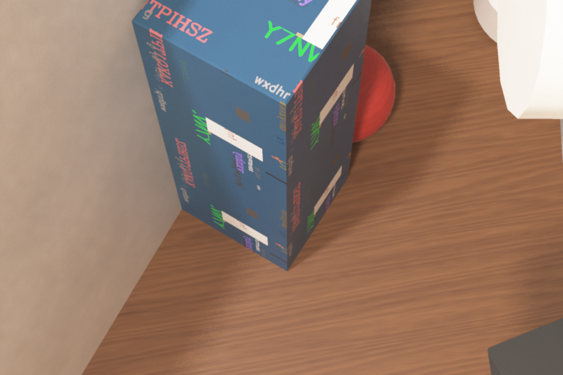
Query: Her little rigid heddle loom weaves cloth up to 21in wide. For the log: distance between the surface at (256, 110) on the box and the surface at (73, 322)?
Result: Somewhere around 6.4in.
